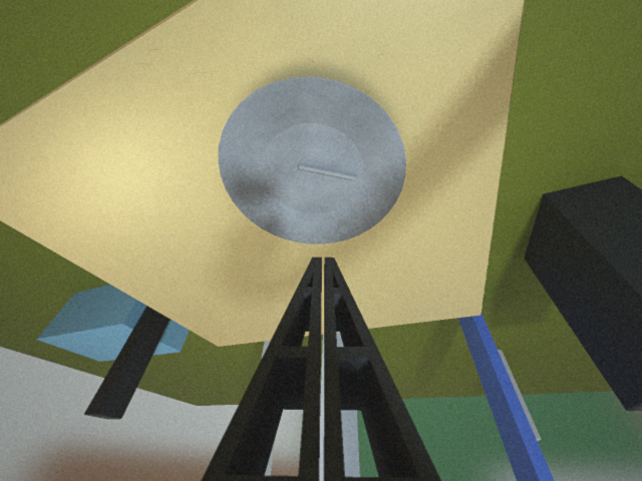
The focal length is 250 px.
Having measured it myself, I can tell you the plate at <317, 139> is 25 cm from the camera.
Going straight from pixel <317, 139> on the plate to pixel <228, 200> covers 14 cm.
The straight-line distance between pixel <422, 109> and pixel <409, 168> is 6 cm.
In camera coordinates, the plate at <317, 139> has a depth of 25 cm.
